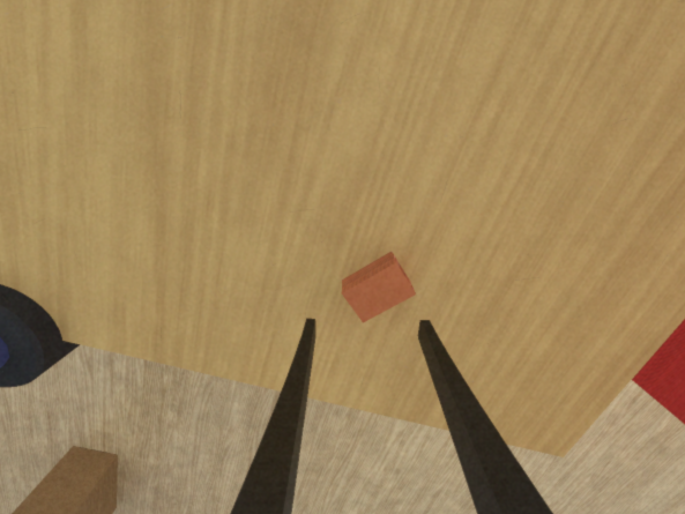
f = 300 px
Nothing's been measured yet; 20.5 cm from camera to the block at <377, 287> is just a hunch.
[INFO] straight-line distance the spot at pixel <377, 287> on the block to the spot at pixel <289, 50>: 15.3 cm.
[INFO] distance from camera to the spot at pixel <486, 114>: 18.4 cm.
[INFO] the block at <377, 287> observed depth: 20.4 cm.
